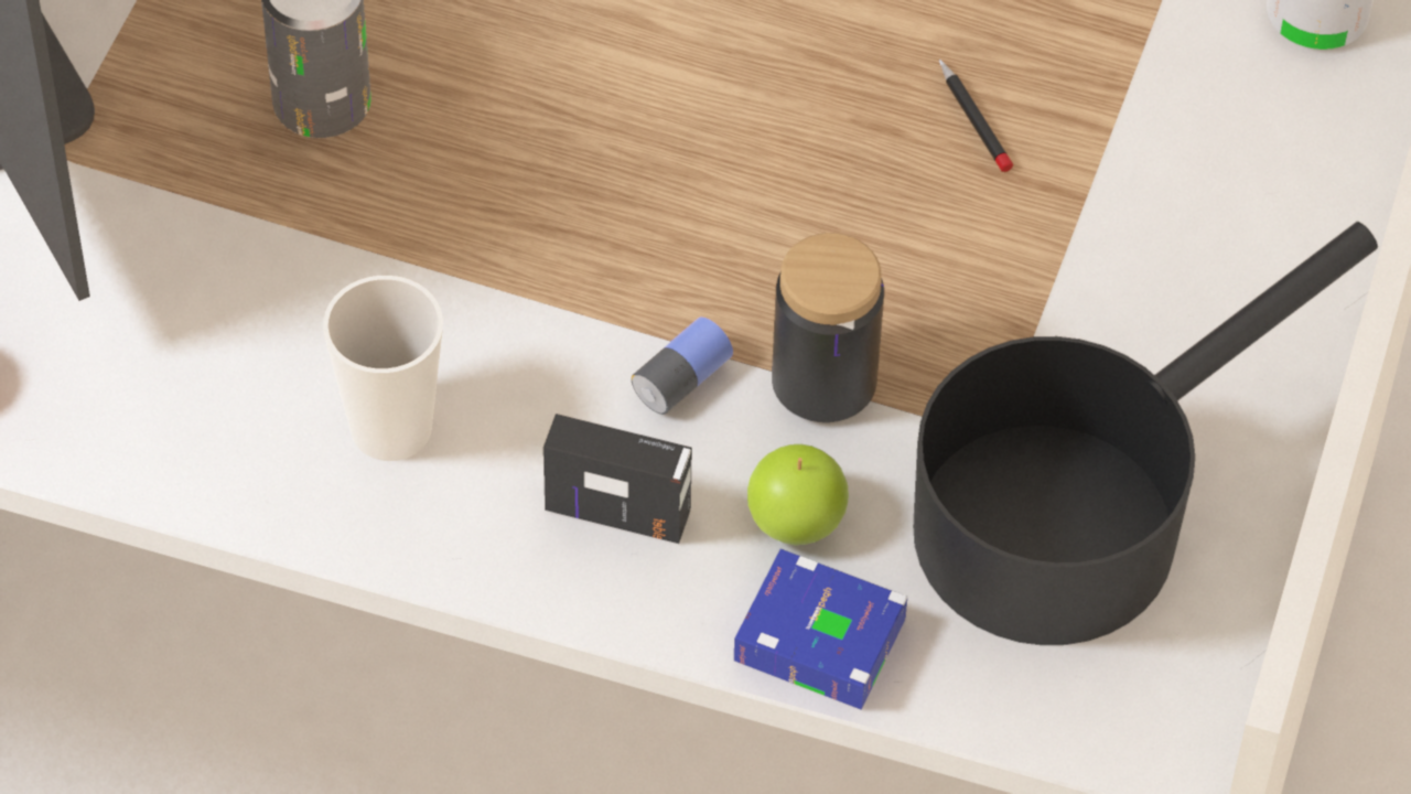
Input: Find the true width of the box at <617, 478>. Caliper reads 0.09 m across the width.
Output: 0.09 m
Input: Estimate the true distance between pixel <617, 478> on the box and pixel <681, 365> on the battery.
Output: Straight line: 0.11 m.
